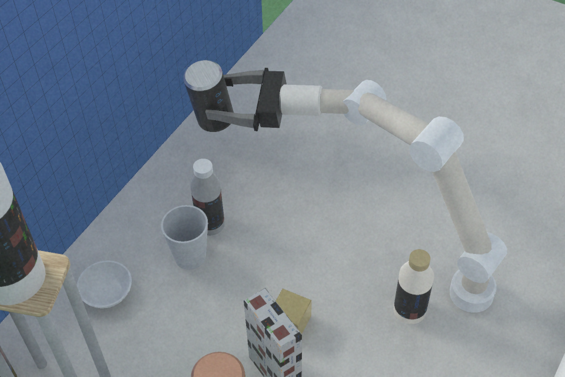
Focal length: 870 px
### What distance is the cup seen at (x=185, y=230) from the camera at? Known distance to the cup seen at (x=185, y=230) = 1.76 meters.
1.76 meters

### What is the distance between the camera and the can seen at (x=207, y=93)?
1.78 meters

